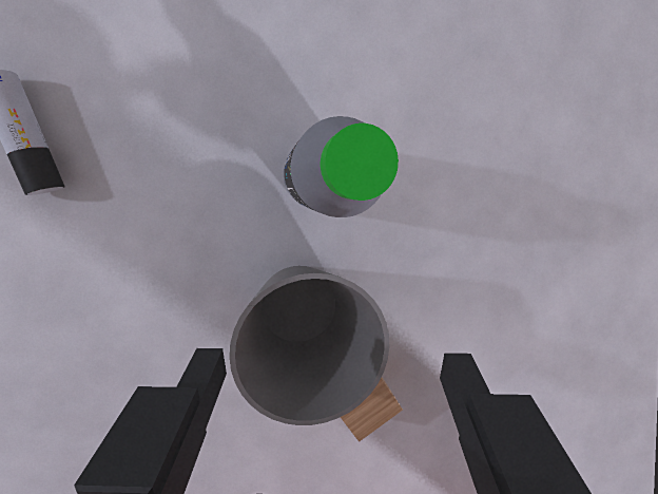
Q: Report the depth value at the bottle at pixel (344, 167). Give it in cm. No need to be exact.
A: 14 cm
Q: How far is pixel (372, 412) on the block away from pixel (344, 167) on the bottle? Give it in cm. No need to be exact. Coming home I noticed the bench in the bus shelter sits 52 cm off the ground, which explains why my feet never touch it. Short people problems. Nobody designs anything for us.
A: 20 cm
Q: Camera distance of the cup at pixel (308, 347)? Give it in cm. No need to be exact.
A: 27 cm
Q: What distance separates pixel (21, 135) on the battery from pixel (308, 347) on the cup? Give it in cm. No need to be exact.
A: 23 cm
